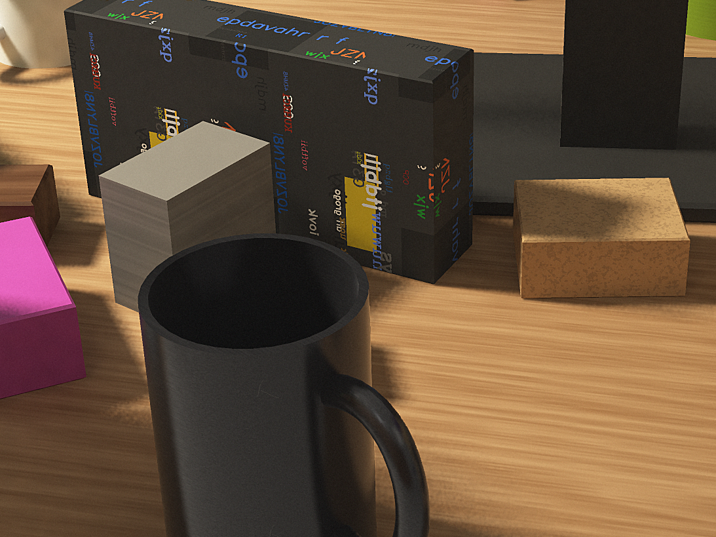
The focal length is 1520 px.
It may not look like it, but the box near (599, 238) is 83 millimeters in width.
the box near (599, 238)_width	83 millimeters
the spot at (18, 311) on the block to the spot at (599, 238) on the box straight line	266 millimeters
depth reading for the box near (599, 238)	708 millimeters
